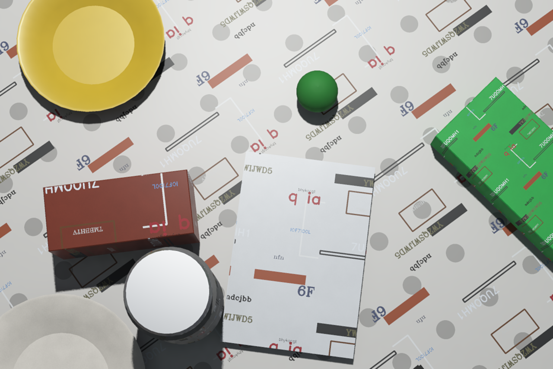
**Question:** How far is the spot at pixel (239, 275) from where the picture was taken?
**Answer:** Estimated at 1.056 m.

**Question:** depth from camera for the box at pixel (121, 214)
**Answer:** Approximately 1.007 m.

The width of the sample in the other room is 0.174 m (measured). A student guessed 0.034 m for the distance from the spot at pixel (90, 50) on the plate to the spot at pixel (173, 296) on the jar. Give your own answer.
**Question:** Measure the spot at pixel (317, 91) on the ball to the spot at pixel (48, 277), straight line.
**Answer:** That's roughly 0.33 m.

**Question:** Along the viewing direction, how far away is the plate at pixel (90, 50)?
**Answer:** Around 1.107 m.

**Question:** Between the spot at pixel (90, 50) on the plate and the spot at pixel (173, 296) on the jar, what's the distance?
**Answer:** 0.318 m

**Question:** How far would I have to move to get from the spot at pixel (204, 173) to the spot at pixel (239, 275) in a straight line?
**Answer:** They're about 0.113 m apart.

